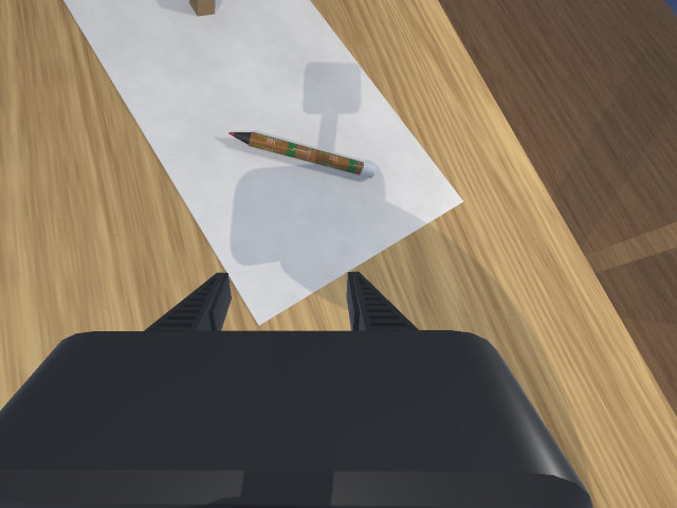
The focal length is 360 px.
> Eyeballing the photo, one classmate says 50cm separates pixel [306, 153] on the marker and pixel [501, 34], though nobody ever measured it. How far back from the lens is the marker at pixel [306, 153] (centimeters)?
About 32.8cm.
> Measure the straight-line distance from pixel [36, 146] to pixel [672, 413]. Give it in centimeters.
About 61.4cm.
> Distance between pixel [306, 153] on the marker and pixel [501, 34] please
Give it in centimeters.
About 264.7cm.
